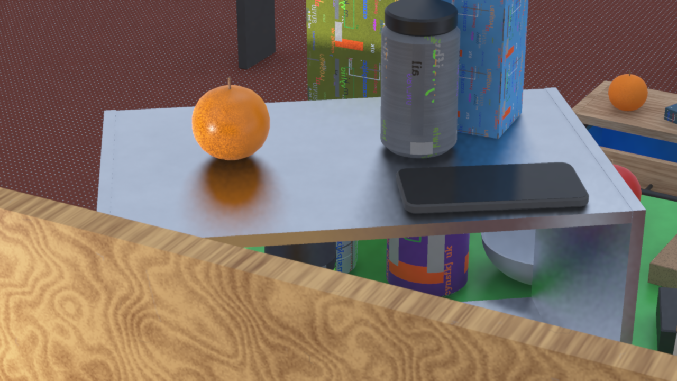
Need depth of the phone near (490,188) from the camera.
110.3 cm
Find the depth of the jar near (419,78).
113.8 cm
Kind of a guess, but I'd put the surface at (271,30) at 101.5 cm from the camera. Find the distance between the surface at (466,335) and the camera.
60.5 cm
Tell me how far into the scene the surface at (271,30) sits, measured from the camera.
466 cm
